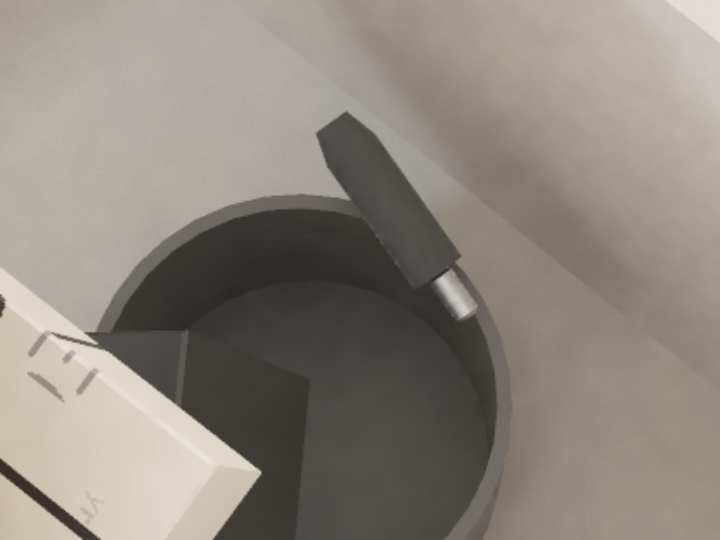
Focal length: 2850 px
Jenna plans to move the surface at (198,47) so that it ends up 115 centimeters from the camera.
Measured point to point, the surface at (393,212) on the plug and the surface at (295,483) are 6.1 centimeters apart.
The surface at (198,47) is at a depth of 67.6 centimeters.
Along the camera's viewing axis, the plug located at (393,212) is 57.4 centimeters out.
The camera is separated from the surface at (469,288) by 58.5 centimeters.
